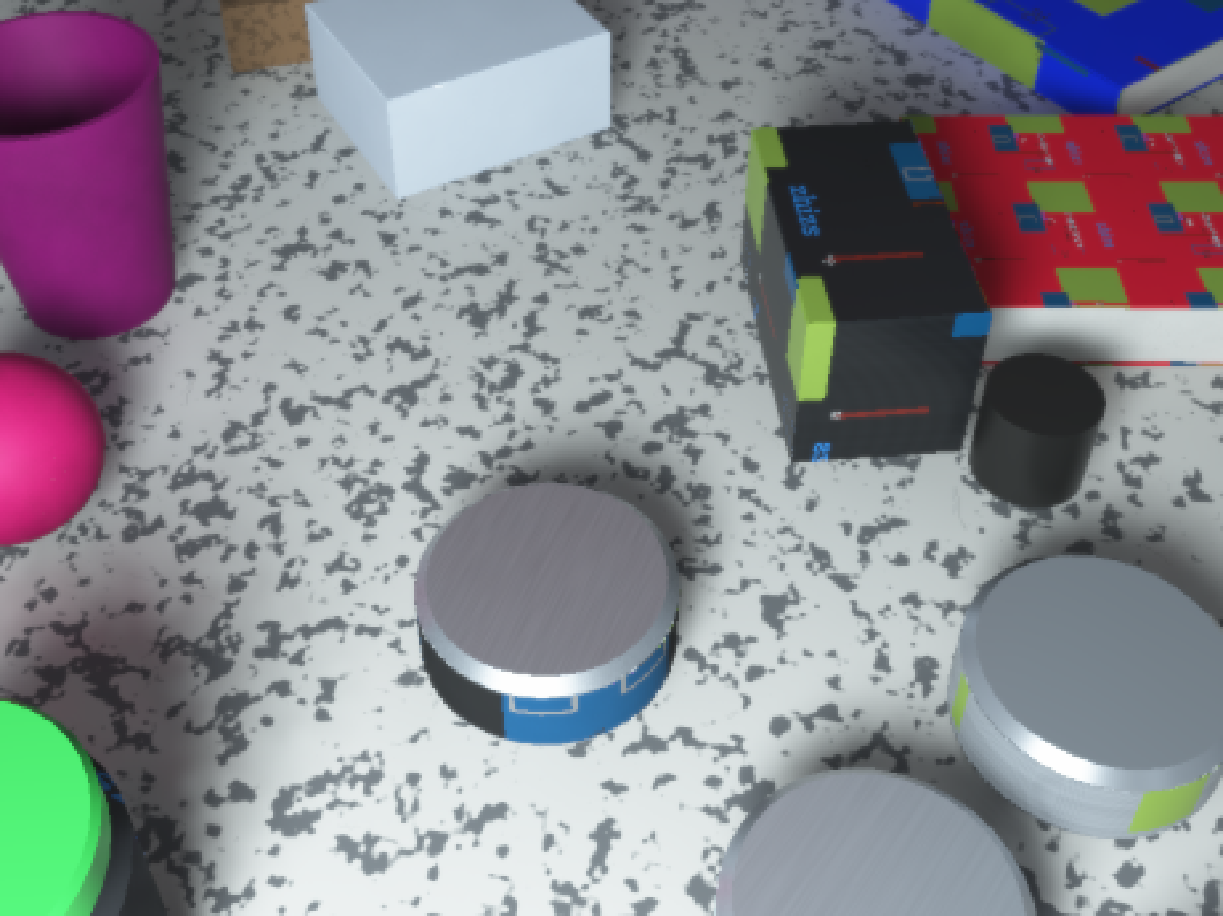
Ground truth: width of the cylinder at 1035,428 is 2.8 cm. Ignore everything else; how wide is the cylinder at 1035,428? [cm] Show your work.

True span ≈ 2.8 cm, as given
Answer: 2.8 cm
